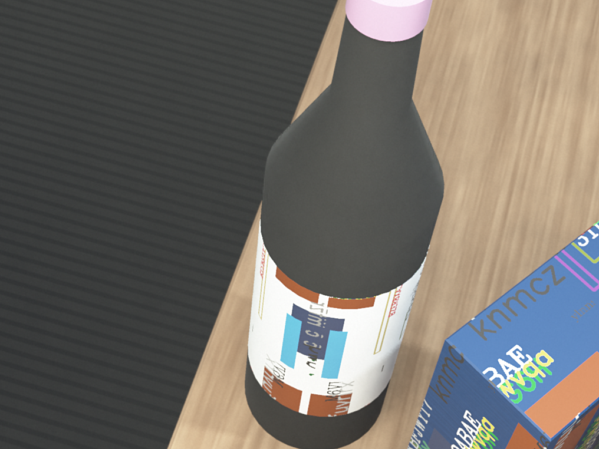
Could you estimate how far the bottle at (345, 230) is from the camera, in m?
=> 0.507 metres.
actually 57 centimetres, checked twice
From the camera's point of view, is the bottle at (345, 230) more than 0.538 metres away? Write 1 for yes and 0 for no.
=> 1
